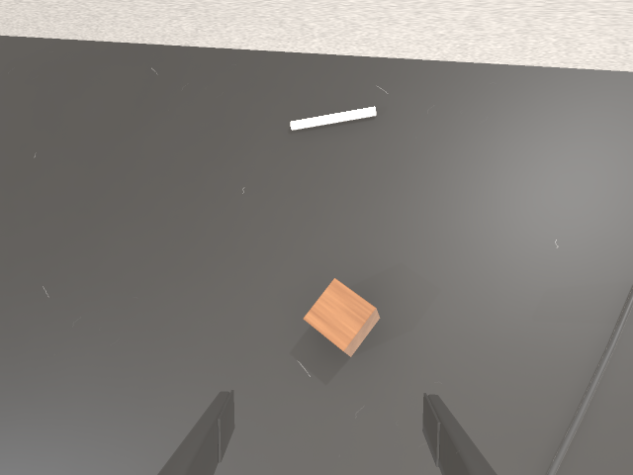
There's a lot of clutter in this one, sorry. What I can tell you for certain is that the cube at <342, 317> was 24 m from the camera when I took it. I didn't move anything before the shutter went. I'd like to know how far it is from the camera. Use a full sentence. It looks closer to 23.5 cm, so I'd double-check that 24 m.
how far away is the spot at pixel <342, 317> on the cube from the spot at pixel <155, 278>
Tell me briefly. About 15.1 cm, straight-line.
